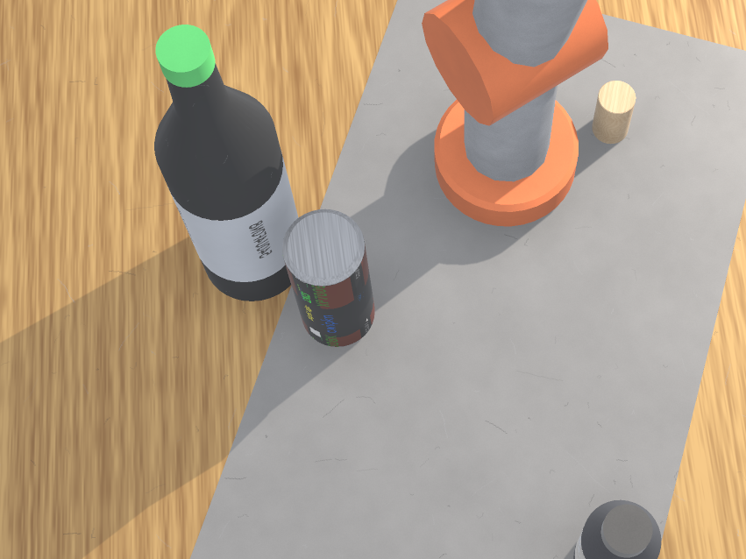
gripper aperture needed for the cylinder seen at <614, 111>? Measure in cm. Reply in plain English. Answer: 2.7 cm, roughly.
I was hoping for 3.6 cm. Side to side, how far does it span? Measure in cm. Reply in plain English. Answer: 2.7 cm wide.
